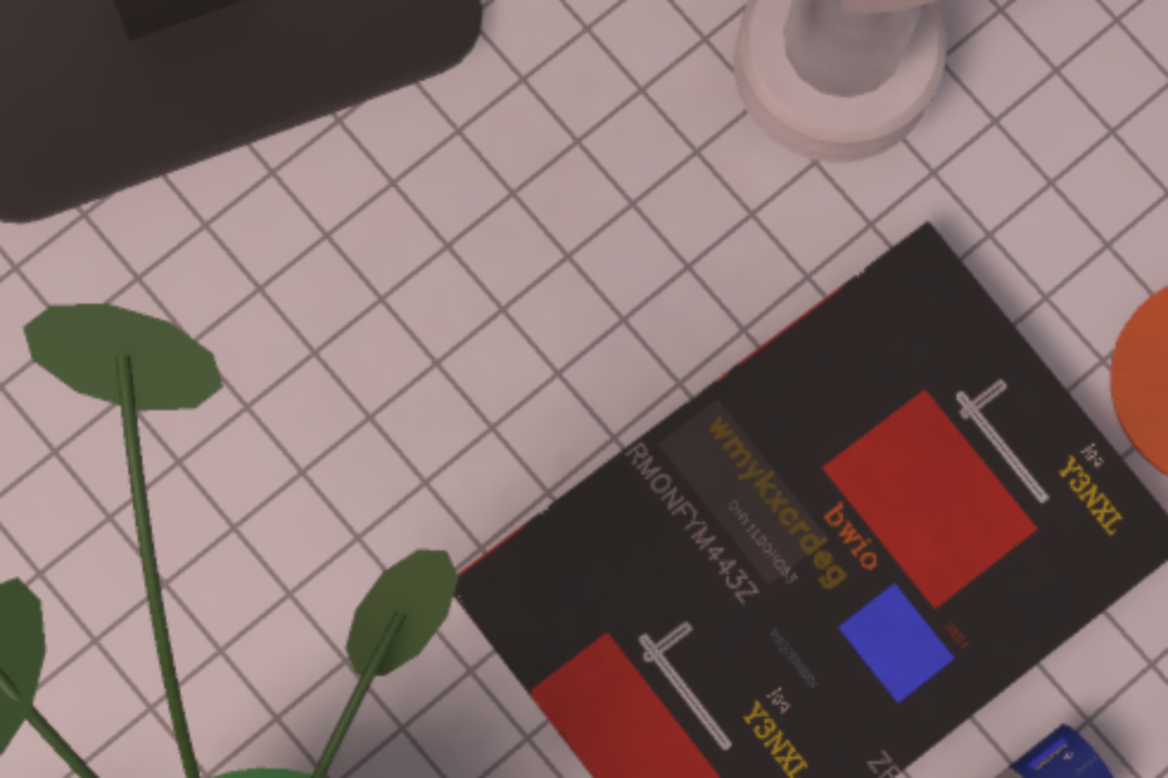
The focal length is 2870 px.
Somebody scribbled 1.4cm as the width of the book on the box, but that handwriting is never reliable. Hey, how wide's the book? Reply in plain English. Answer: Something like 16.2cm.
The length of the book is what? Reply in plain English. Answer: About 23.9cm.
